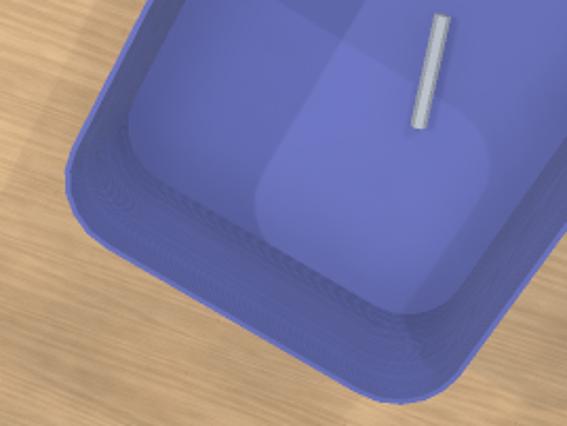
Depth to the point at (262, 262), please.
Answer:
20.9 inches
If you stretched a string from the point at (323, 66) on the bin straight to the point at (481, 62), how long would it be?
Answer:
2.8 inches
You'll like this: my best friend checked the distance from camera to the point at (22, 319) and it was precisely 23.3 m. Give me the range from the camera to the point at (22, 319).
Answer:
It looks closer to 23.3 inches, so I'd double-check that 23.3 m.
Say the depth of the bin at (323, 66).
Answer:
20.4 inches
